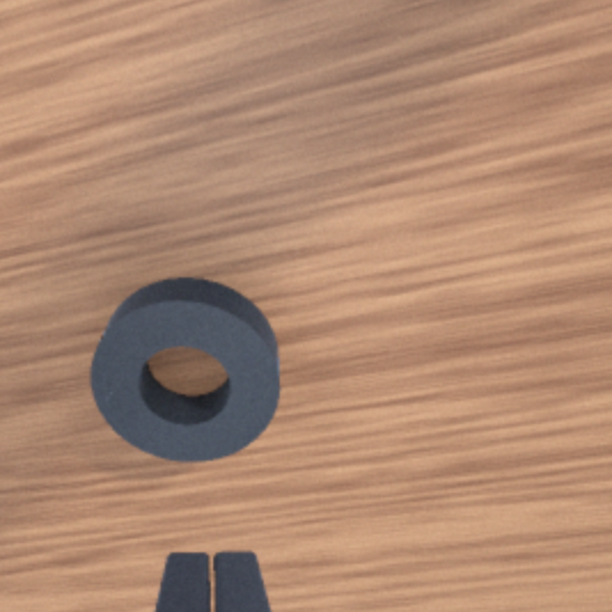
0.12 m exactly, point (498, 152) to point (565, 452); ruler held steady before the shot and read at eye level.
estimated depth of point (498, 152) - 0.211 m.
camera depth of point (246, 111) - 0.199 m.
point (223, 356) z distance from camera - 0.214 m.
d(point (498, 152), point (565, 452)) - 0.12 m.
